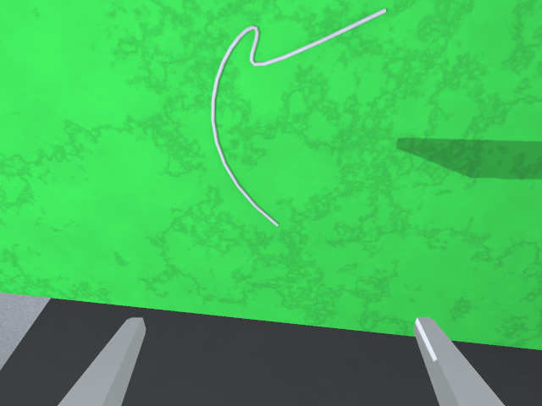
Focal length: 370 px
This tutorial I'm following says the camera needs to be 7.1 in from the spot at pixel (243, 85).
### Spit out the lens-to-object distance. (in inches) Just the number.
11.5

